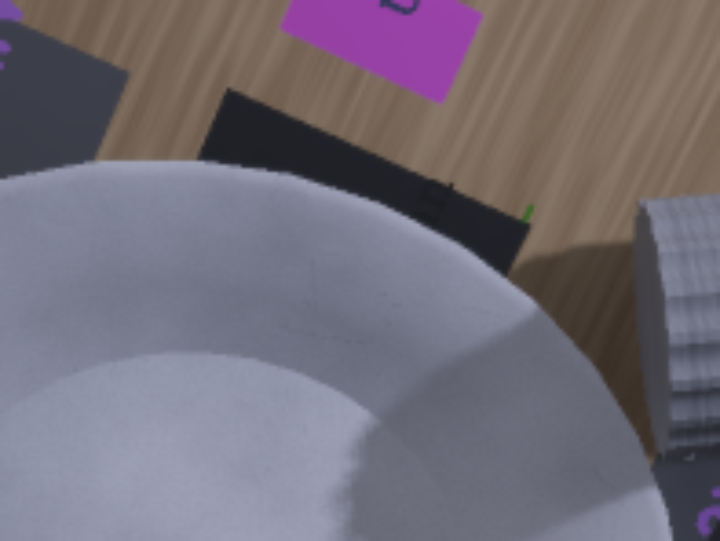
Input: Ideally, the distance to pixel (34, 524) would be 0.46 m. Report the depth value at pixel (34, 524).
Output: 0.339 m
